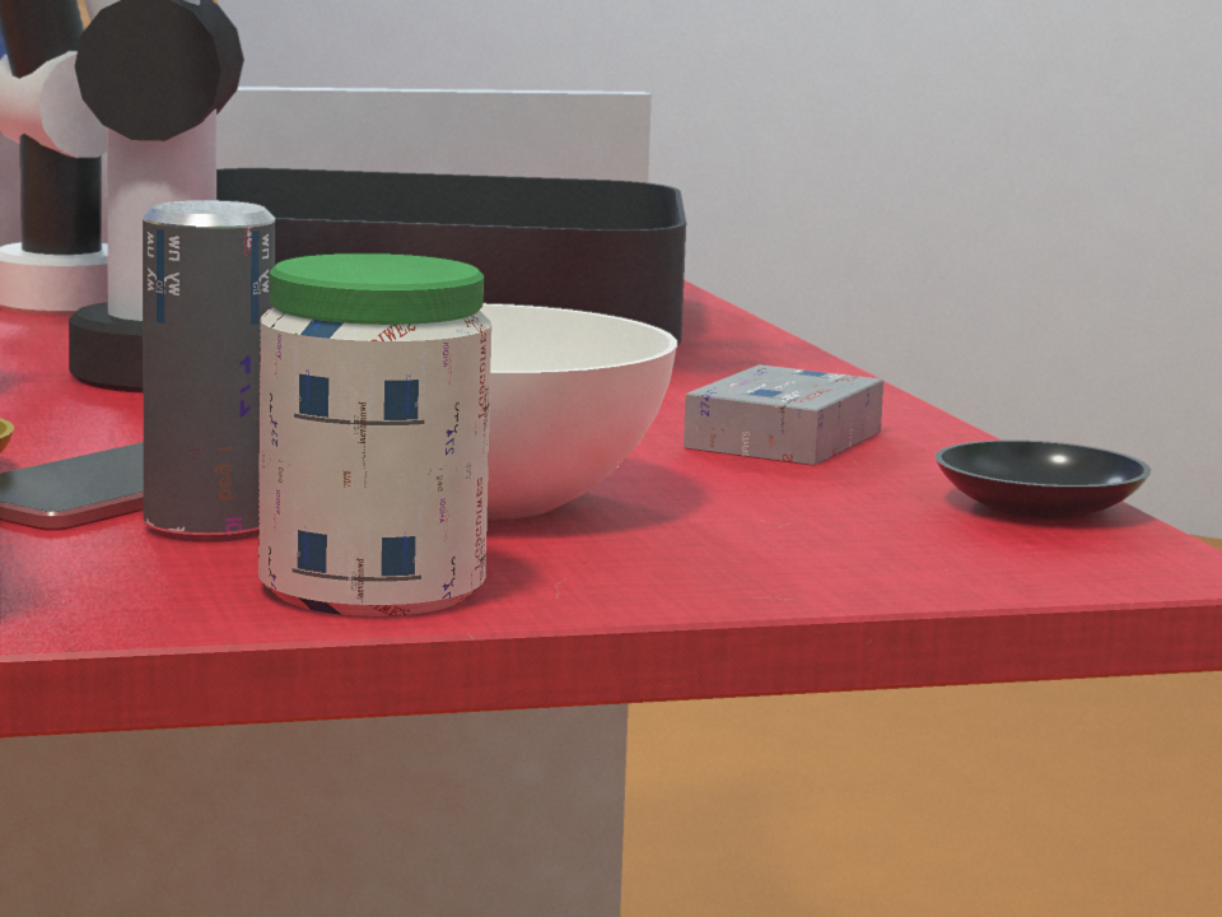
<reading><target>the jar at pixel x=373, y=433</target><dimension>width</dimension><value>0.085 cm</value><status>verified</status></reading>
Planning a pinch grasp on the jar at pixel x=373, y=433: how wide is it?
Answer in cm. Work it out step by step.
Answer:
0.085 cm can't be right, so I'll go by the picture.
Depth ≈ 99.9 cm
Edges: (260, 434), (488, 435)
Span in pixels = √((488 − 260)² + (435 − 434)²) = 228 px
Focal length ≈ 2680 px
Real span = depth × span in pixels ÷ focal length = 99.9 × 228 ÷ 2680 = 8.5 cm
